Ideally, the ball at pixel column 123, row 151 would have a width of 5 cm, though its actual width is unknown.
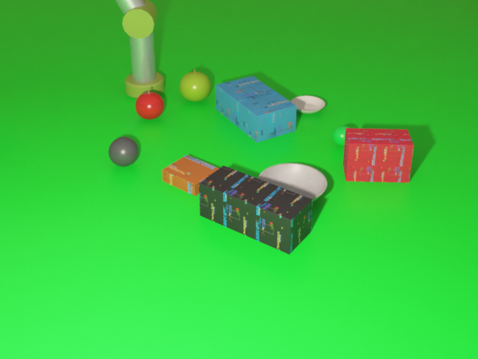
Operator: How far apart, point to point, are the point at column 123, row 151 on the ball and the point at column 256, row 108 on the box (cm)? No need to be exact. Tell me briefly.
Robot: Just about 29 cm.
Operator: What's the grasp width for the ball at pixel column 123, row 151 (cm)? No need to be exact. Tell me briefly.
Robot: Around 6 cm, I'd say.
